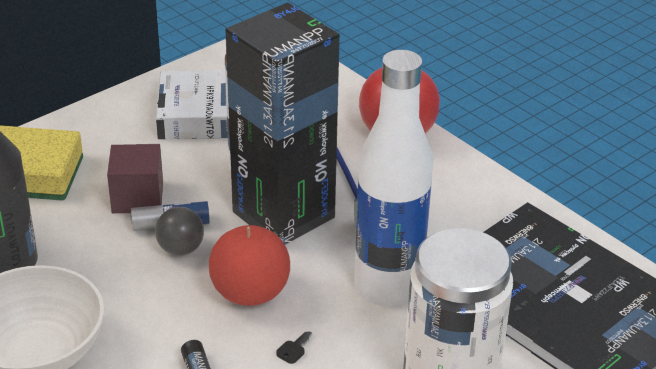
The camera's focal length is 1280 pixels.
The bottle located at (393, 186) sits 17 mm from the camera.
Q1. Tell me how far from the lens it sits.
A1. About 1012 mm, going by the photo. Is 17 mm a typo?

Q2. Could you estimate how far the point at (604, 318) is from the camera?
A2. Depth: 1066 mm.

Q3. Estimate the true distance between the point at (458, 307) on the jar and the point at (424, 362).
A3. It's about 68 mm.

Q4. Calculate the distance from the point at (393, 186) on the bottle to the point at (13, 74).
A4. Roughly 737 mm in a straight line.

